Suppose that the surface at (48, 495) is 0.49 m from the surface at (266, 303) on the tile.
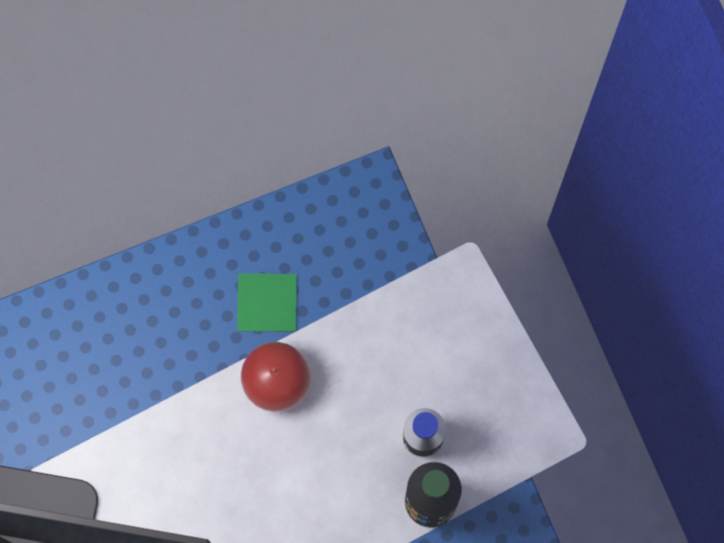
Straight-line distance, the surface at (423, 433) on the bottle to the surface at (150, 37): 1.92 m.
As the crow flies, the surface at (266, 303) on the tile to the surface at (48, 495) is 0.49 m.
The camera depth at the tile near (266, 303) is 3.35 m.
